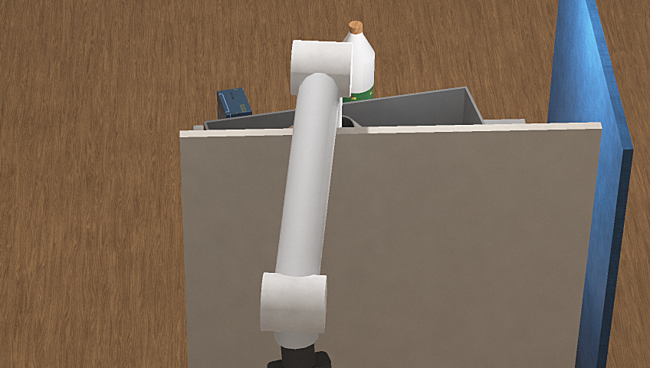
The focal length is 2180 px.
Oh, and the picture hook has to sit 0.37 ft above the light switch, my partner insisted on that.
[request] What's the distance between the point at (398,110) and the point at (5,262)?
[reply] 5.4 ft
